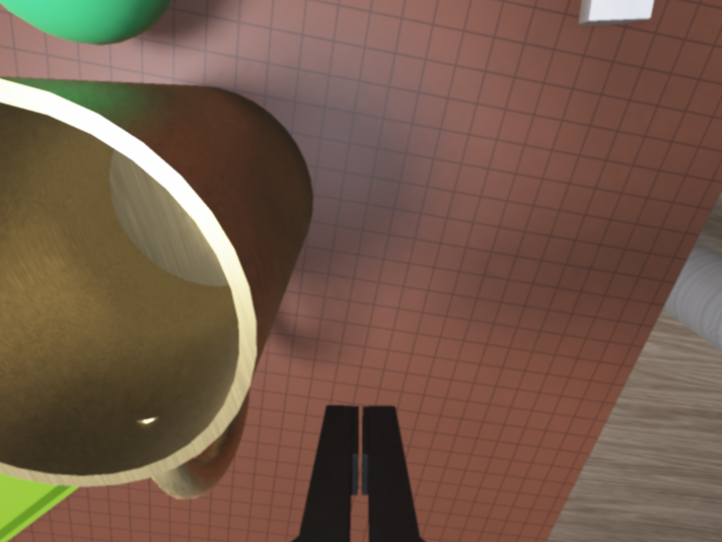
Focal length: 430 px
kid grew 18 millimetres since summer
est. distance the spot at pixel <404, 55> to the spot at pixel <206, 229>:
110 millimetres
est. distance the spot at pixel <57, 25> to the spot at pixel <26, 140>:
31 millimetres
